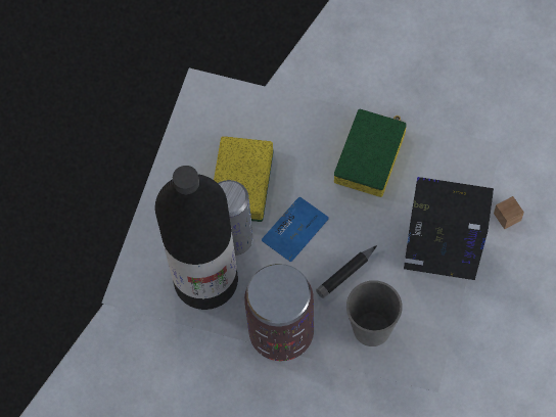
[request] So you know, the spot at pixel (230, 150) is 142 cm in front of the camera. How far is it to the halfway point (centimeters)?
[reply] 71 cm
